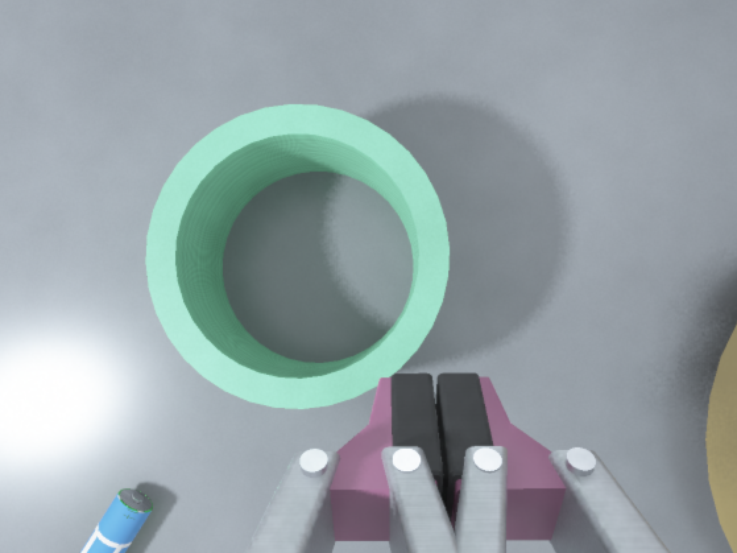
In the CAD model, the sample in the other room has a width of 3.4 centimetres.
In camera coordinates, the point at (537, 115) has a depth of 21.9 centimetres.
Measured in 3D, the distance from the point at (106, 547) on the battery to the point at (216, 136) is 15.4 centimetres.
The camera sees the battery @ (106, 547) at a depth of 20.3 centimetres.
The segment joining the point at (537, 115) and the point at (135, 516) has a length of 21.7 centimetres.
